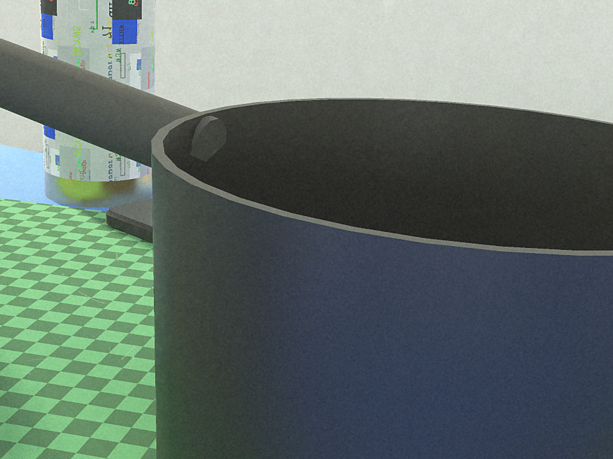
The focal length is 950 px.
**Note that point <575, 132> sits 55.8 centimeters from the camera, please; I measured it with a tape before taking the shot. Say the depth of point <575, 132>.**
55.8 centimeters.

